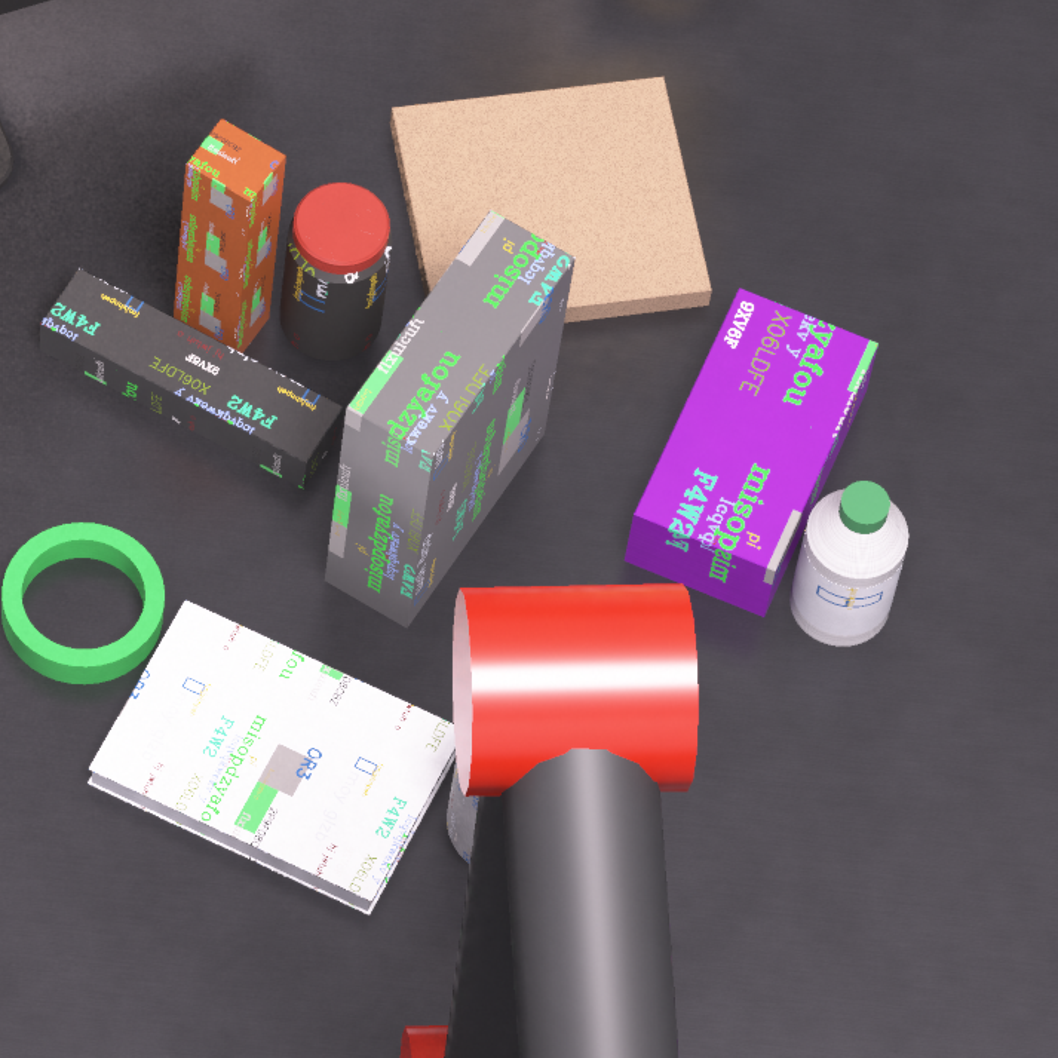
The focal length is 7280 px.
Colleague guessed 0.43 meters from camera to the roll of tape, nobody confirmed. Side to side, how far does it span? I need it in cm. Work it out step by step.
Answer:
Distance from the camera ≈ 446.5 cm
Opposite edges: (2, 603), (163, 603)
Size in the image = 163 − 2 = 161 px
Real size = distance from the camera × size in the image / focal length = 446.5 × 161 / 7280 = 9.9 cm
